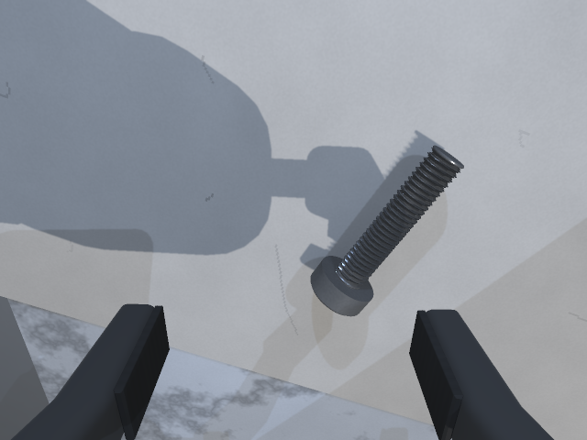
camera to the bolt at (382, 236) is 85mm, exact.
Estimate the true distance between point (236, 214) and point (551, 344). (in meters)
0.091 m
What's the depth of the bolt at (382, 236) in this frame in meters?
0.085 m
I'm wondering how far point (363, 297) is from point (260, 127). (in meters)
0.044 m
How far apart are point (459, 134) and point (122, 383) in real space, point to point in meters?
0.076 m
